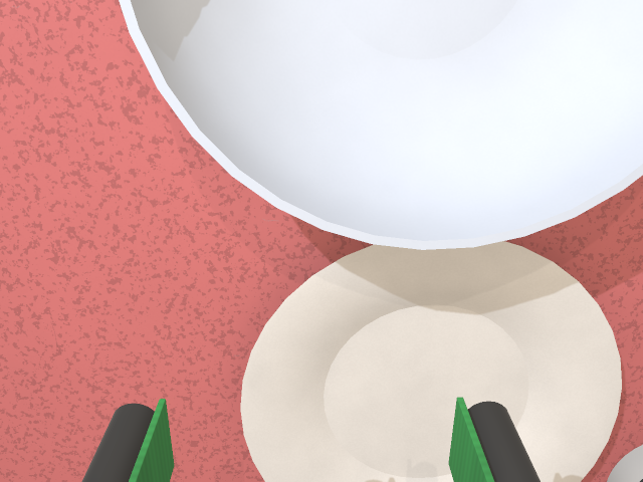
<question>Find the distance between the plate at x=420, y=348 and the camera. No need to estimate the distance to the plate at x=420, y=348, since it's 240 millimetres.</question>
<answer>No need to estimate: it's 240 millimetres.</answer>
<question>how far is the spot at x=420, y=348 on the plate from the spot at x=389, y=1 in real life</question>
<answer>It comes to 137 millimetres.</answer>
